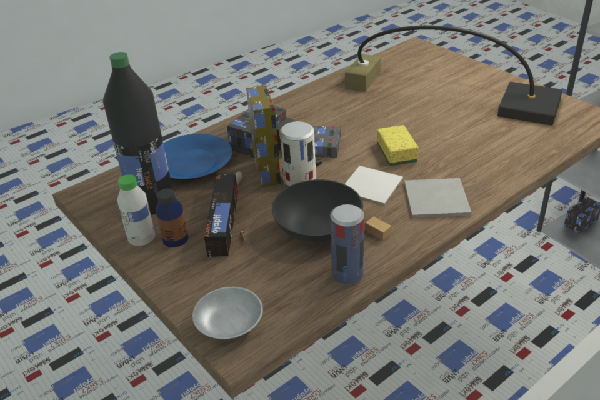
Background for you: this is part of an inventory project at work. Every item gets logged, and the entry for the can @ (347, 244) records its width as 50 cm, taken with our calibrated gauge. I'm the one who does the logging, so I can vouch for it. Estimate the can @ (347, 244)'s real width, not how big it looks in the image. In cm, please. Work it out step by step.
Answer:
50 cm can't be right, so I'll go by the picture.
Distance ≈ 105.3 cm
Edge pixels: (331, 244), (363, 244)
Apparent size = 363 − 331 = 32 px
Focal length ≈ 660 px
Real size = distance × apparent size ÷ focal length = 105.3 × 32 ÷ 660 = 5.1 cm
